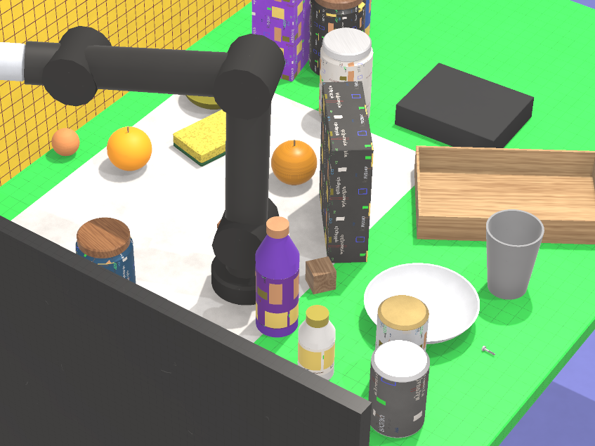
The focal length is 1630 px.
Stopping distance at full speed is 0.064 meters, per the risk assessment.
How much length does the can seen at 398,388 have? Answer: 0.12 meters
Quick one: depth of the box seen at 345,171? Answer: 2.22 meters
